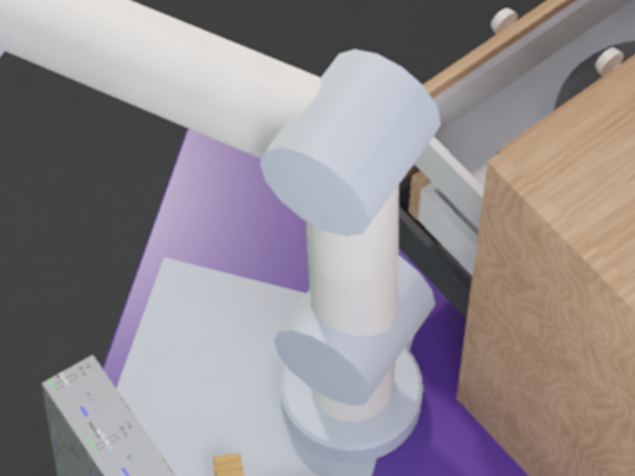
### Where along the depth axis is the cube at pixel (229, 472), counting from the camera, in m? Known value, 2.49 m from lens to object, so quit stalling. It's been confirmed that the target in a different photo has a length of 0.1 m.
I'll go with the given 2.49 m.

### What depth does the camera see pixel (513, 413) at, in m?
The camera is 2.46 m from pixel (513, 413).

